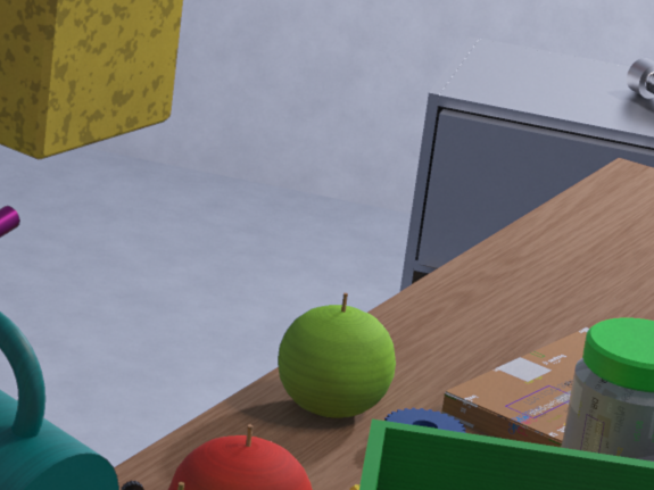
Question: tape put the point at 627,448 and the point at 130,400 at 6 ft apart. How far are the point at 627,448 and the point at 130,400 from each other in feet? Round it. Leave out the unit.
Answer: 6

